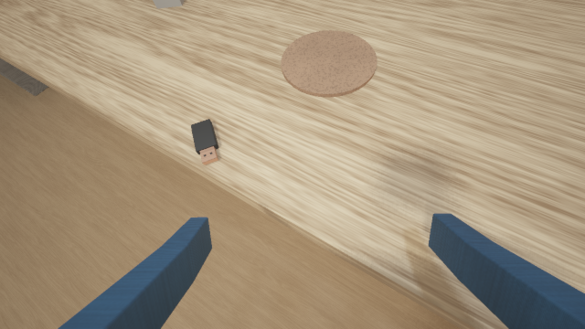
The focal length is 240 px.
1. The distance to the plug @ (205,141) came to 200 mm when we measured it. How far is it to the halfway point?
100 mm
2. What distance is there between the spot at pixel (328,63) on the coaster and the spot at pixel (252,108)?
roughly 90 mm
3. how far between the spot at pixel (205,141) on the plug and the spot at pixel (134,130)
roughly 79 mm
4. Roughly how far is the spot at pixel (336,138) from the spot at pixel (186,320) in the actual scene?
roughly 897 mm
